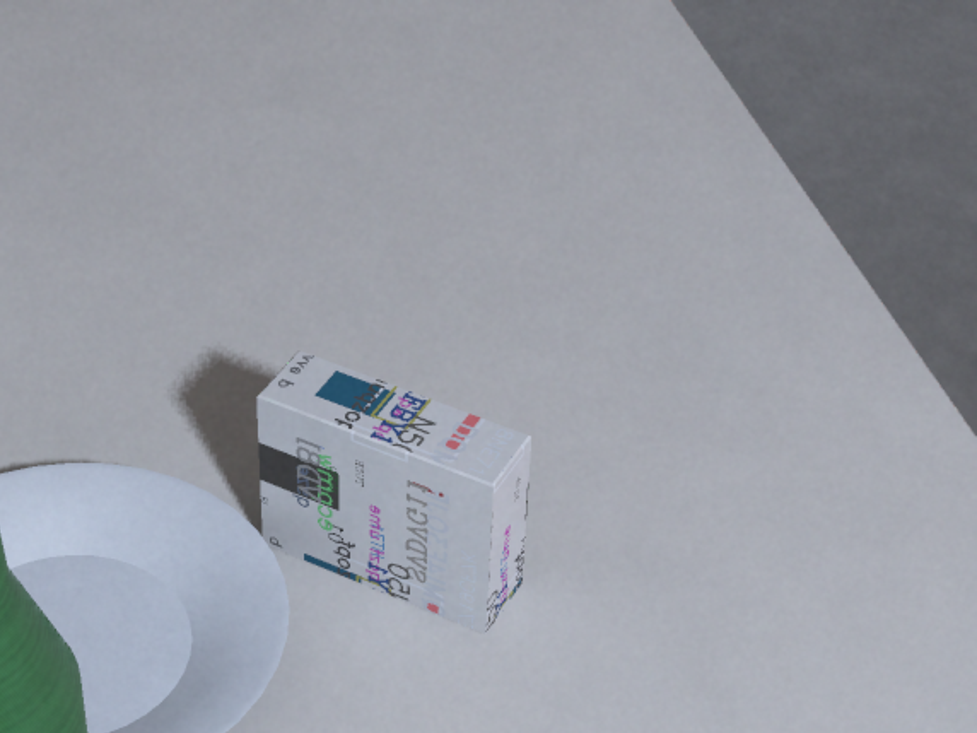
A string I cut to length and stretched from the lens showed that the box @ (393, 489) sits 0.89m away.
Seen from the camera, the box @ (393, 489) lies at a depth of 0.89m.
